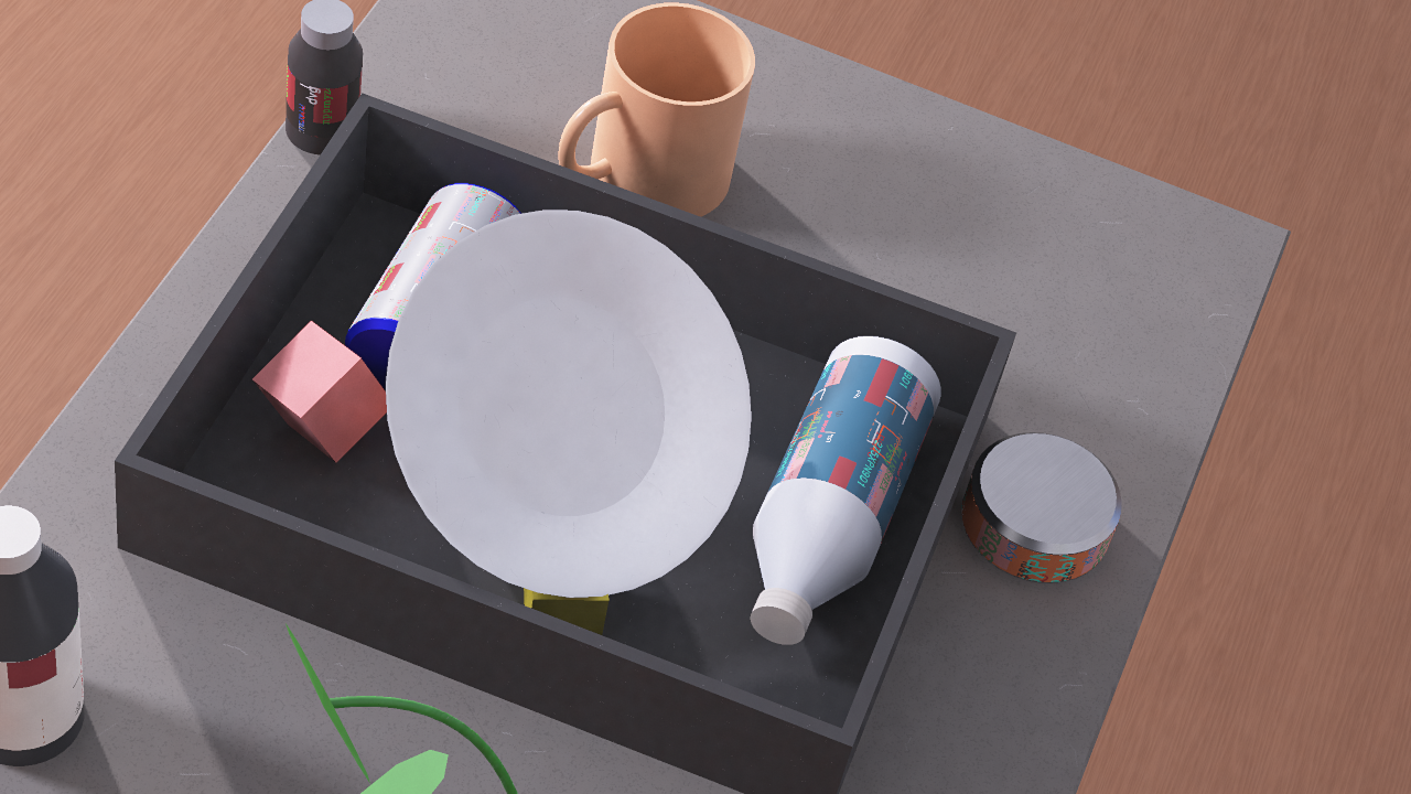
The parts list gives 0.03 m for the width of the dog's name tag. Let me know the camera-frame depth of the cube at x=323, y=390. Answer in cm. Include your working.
Actual size ≈ 6.3 cm
Edge pixels: (282, 349), (365, 432)
Size in pixels = √((365 − 282)² + (432 − 349)²) = 117 px
Focal length ≈ 2780 px
Distance = focal length × actual size / size in pixels = 2780 × 6.3 / 117 = 149.7 cm
